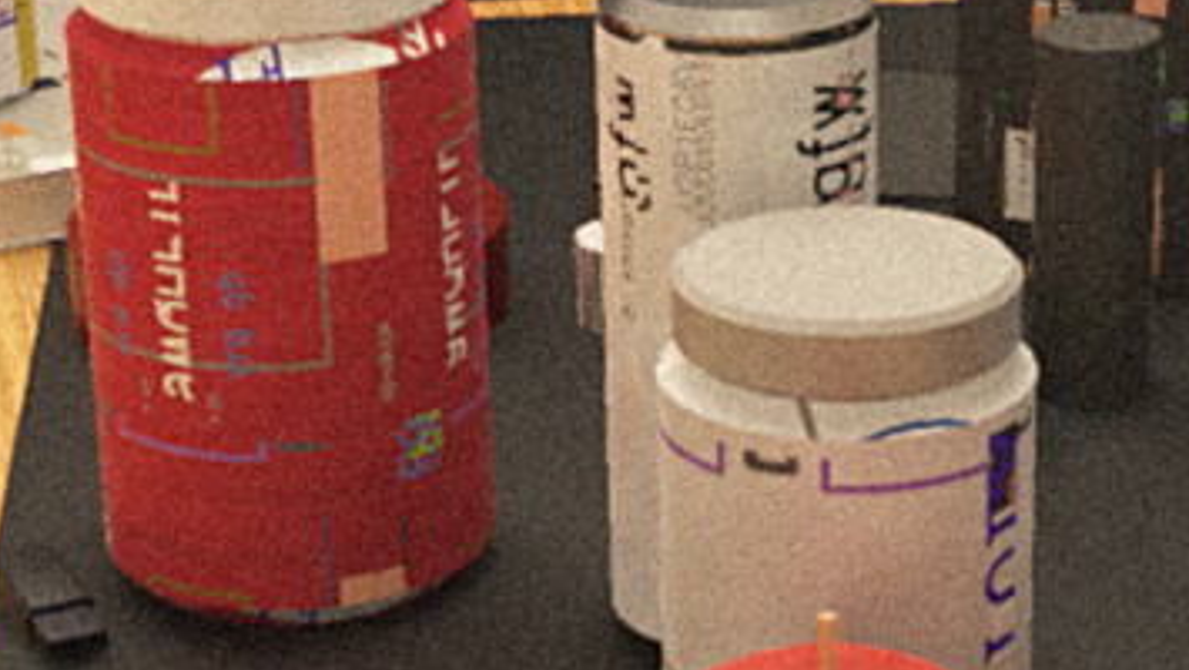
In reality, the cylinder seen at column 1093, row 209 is 0.027 meters wide.
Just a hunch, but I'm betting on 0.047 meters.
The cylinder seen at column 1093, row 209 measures 0.027 meters across.
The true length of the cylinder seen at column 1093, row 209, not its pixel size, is 0.09 meters.
